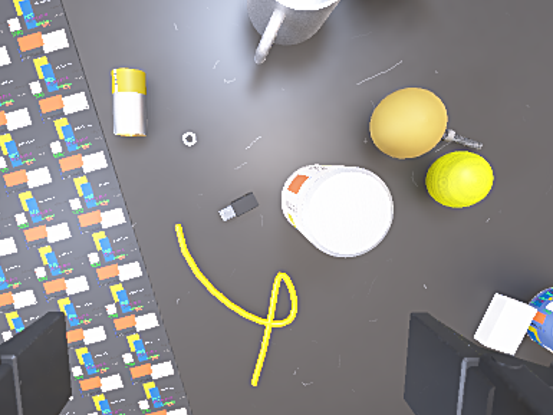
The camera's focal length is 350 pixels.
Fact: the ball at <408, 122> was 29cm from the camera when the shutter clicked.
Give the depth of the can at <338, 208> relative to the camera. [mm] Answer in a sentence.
The depth is 249 millimeters.

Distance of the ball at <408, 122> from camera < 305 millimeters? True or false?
True

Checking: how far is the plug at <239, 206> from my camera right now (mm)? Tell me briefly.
320 millimeters.

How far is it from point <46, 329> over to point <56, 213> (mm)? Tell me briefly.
Straight line: 932 millimeters.

